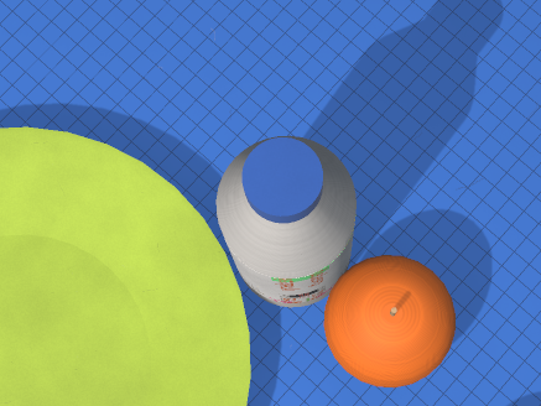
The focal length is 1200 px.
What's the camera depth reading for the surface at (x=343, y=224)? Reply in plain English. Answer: The surface at (x=343, y=224) is at a depth of 47.8cm.
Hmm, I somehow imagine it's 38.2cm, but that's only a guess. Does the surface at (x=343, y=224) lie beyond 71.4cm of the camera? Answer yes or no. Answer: no
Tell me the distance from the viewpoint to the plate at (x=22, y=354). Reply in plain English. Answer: The plate at (x=22, y=354) has a depth from the camera of 58cm.
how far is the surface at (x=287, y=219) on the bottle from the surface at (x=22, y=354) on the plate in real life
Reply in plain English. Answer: Straight-line distance, the surface at (x=22, y=354) on the plate to the surface at (x=287, y=219) on the bottle: 19.4cm.
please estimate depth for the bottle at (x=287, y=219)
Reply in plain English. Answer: Seen from the camera, the bottle at (x=287, y=219) lies at a depth of 44.6cm.
